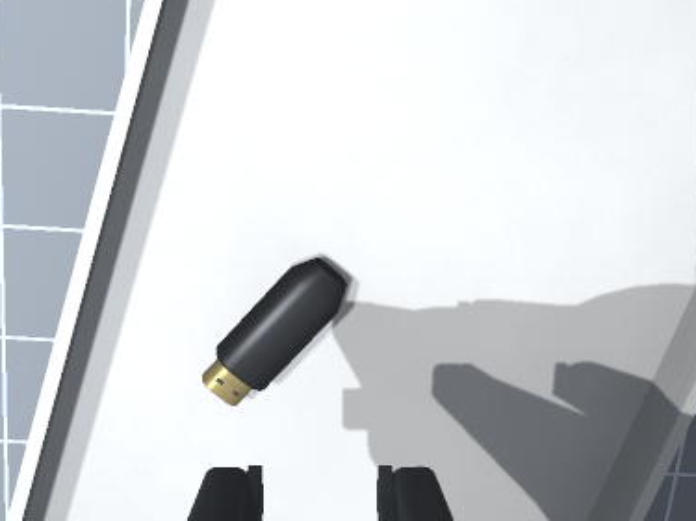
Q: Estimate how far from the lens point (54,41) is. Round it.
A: 25 cm
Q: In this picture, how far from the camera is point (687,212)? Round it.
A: 27 cm
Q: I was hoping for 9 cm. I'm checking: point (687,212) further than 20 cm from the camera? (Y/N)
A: Y
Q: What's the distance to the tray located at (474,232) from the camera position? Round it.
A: 27 cm
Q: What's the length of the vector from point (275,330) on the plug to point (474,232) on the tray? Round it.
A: 5 cm
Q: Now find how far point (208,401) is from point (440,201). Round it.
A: 8 cm
